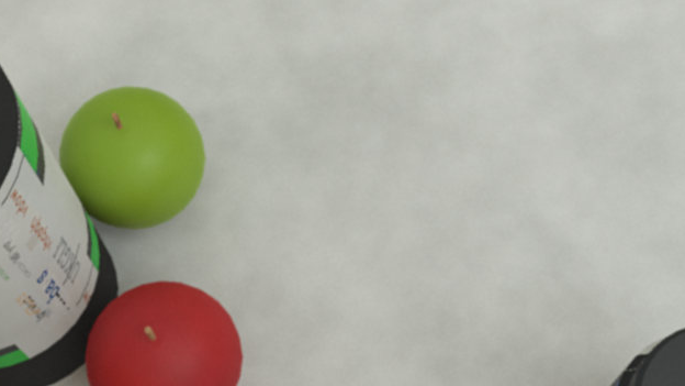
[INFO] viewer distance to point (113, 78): 0.537 m
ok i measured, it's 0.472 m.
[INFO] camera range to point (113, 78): 0.472 m
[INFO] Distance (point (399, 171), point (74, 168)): 0.131 m
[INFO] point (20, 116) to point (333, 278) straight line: 0.16 m
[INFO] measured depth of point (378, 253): 0.437 m
